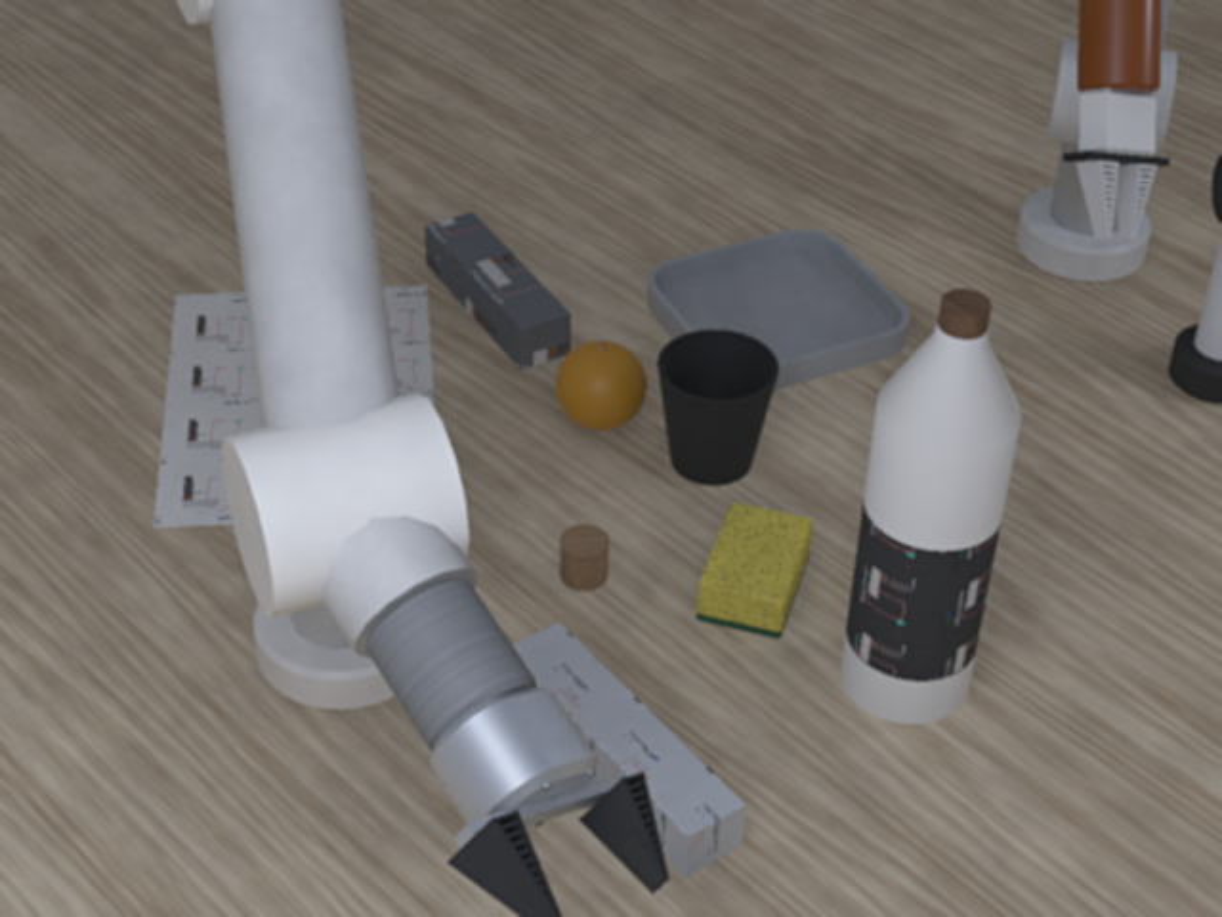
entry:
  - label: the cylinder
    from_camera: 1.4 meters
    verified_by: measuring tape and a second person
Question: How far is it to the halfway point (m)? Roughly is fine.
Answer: Going by the figure you gave, it's 0.7 meters.

